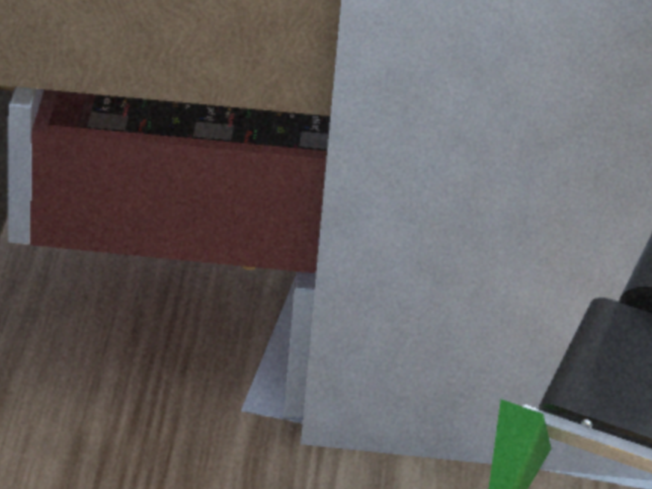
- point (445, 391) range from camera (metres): 1.4
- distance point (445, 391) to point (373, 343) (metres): 0.05
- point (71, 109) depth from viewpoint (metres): 1.45
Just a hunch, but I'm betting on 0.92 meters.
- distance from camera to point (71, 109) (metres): 1.45
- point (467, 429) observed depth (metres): 1.42
